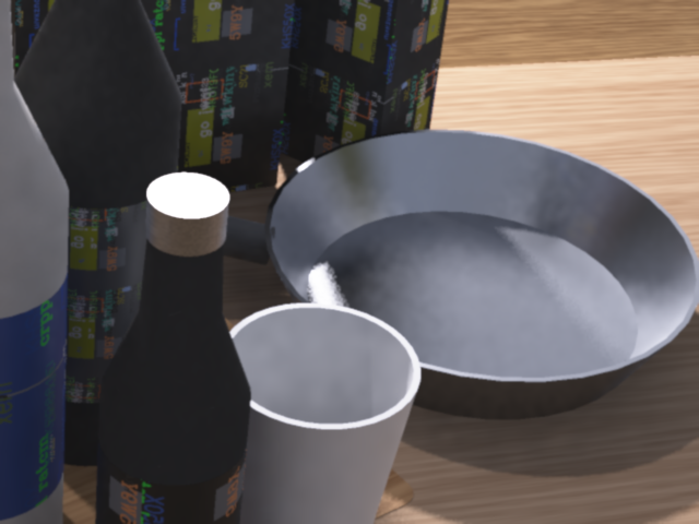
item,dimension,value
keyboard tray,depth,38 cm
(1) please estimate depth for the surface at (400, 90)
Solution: 110 cm from the camera.
